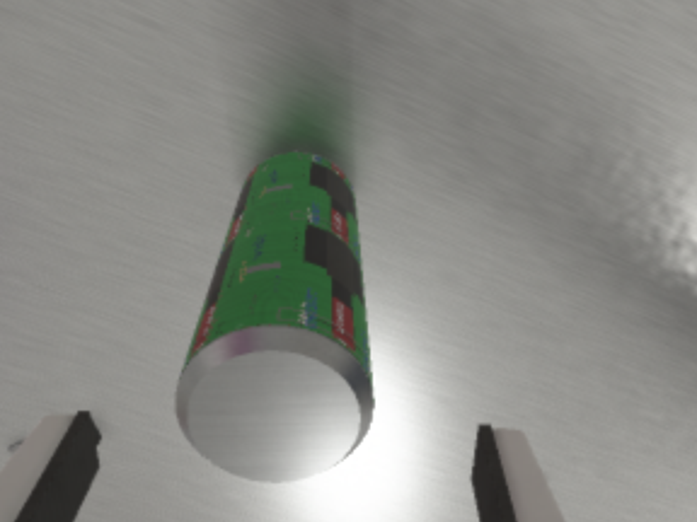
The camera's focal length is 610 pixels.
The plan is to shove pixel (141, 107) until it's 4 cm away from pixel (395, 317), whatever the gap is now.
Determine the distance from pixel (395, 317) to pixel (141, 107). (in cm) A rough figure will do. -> 16
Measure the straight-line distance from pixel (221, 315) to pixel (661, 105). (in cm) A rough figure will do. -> 21
